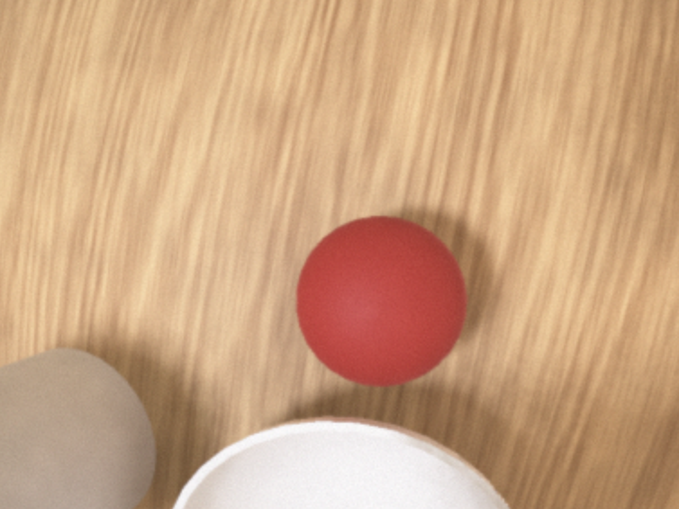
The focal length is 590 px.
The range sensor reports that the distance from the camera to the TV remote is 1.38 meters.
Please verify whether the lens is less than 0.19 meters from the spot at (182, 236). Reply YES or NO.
NO
